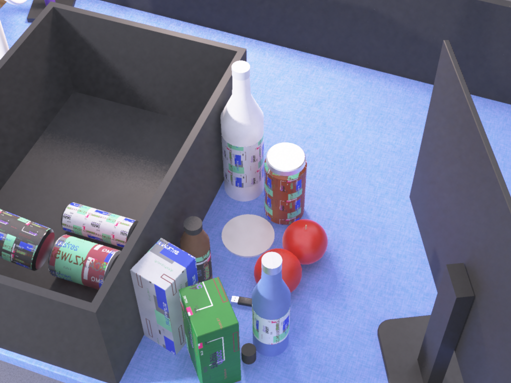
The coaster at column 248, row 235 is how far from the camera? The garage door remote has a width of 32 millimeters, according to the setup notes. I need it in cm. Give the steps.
Actual size ≈ 9.6 cm
Edges: (221, 236), (274, 236)
Size in the image = 274 − 221 = 53 px
Focal length ≈ 810 px
Distance from the camera = focal length × actual size / size in the image = 810 × 9.6 / 53 = 146.7 cm
